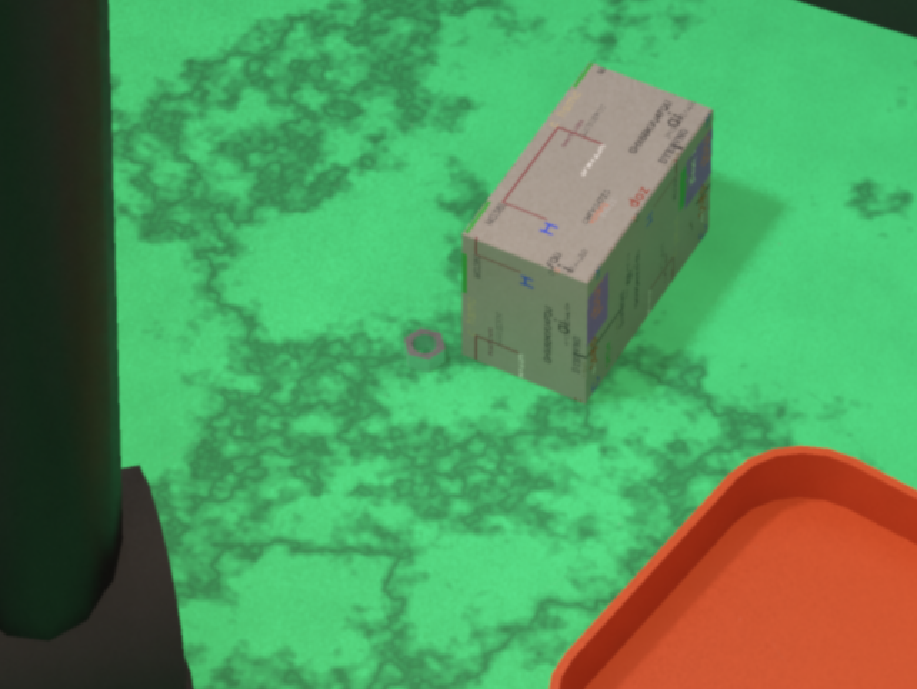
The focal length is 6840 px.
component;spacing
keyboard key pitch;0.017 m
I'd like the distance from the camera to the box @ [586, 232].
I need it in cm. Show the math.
Actual size ≈ 14.0 cm
Edge pixels: (490, 365), (681, 97)
Apparent size = √((681 − 490)² + (365 − 97)²) = 329 px
Distance = focal length × actual size / apparent size = 6840 × 14.0 / 329 = 291.1 cm
